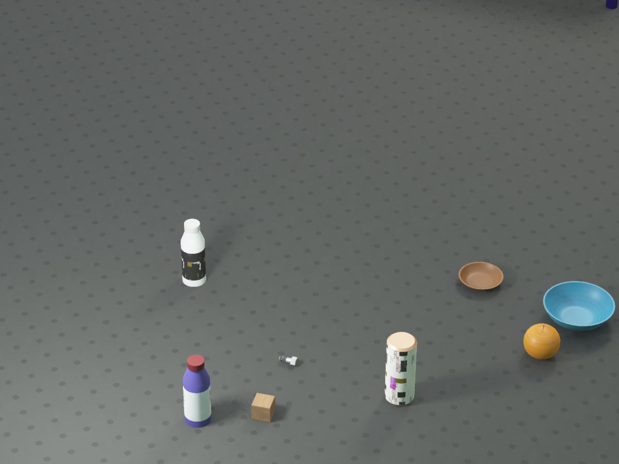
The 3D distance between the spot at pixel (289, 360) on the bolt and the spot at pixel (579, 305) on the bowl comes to 58 cm.
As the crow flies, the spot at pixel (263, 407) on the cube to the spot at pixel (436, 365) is 35 cm.
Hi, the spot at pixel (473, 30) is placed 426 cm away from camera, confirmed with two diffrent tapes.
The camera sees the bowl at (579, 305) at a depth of 346 cm.
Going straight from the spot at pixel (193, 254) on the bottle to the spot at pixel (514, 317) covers 60 cm.
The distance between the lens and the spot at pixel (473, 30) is 426 cm.
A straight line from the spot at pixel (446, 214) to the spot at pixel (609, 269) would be 35 cm long.
